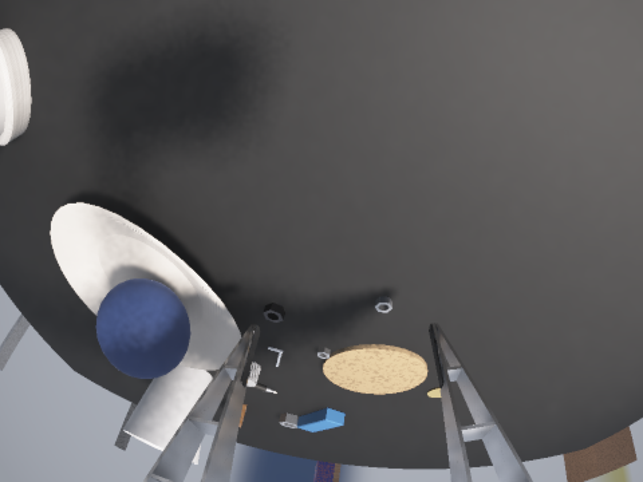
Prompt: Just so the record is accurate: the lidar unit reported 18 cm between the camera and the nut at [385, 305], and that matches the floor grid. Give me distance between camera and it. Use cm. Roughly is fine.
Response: 18 cm

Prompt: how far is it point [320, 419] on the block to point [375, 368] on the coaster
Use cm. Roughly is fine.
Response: around 14 cm

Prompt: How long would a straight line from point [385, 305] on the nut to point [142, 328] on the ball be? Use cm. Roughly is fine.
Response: around 15 cm

